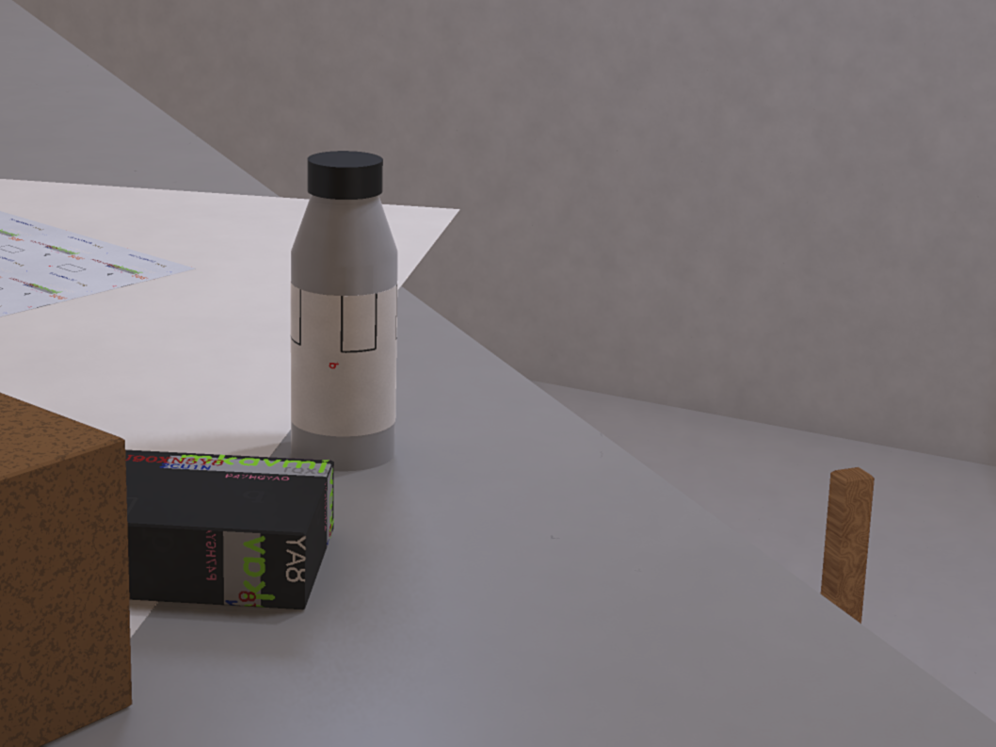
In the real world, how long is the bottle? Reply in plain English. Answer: Looks like 12.8 cm.
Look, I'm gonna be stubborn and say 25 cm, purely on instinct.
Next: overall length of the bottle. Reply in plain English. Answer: 12.8 cm.
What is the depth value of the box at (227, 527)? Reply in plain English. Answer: Approximately 68.8 cm.
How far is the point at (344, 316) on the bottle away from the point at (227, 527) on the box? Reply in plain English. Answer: Roughly 13.8 cm in a straight line.
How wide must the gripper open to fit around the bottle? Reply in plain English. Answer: 4.2 cm
